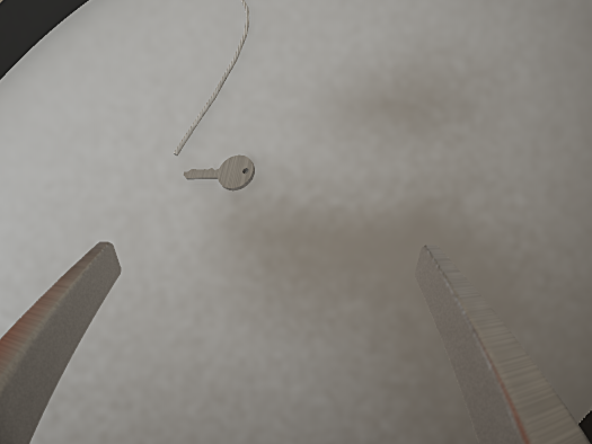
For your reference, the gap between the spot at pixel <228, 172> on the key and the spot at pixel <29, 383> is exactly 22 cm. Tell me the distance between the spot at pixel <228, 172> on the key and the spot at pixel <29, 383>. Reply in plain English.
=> The stated value is 22 cm.
